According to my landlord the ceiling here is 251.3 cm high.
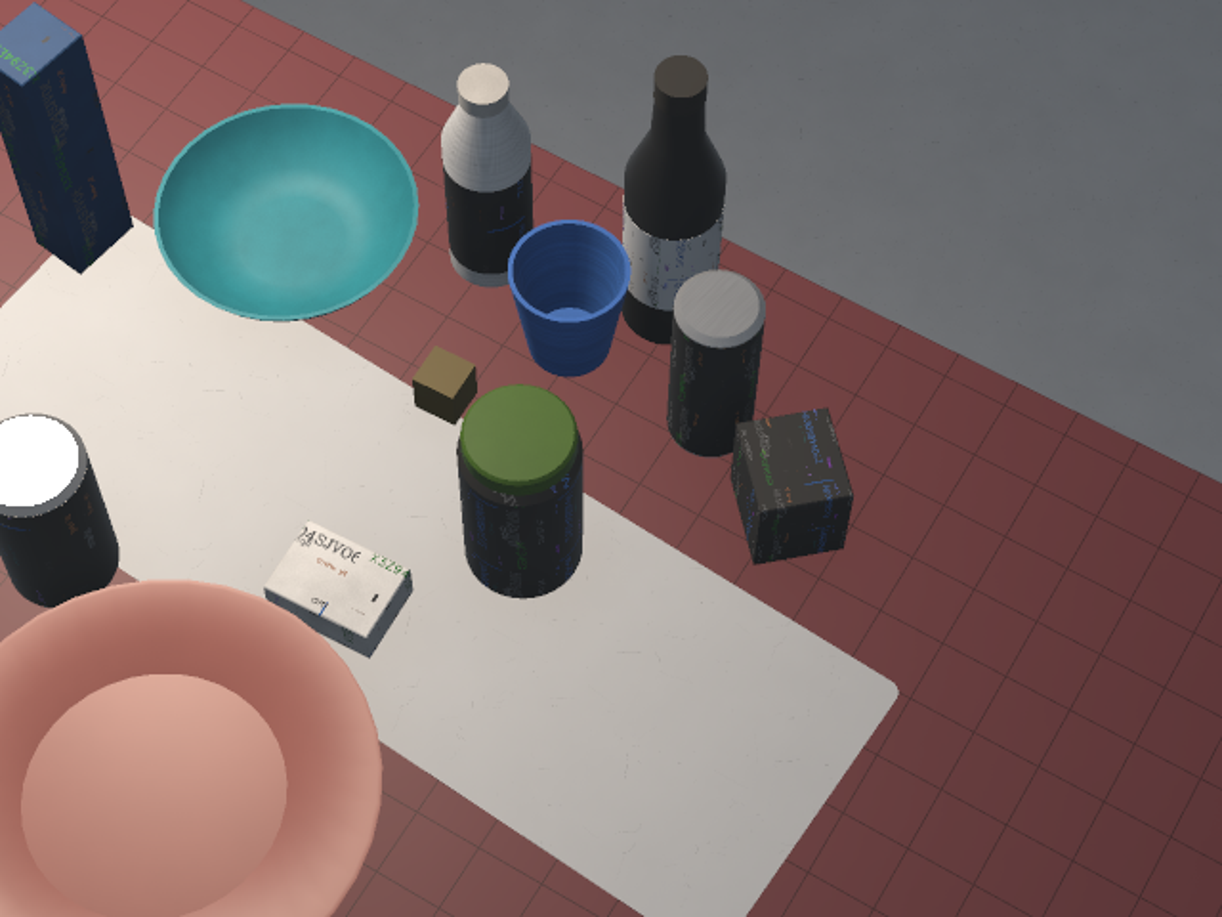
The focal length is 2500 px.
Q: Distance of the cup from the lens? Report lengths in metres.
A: 1.56m.
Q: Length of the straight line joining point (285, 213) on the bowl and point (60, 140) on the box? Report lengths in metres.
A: 0.18m.
